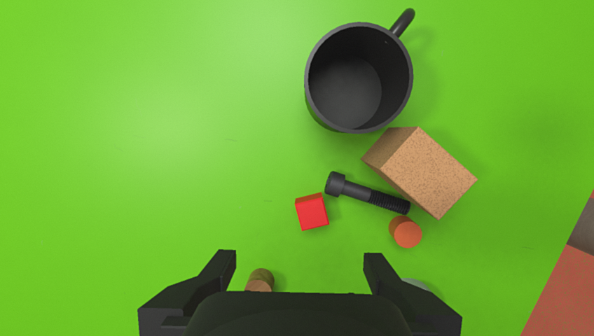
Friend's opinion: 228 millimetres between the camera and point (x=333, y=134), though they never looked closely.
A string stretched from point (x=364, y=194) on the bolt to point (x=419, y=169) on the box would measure 80 millimetres.
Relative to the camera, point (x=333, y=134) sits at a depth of 317 millimetres.
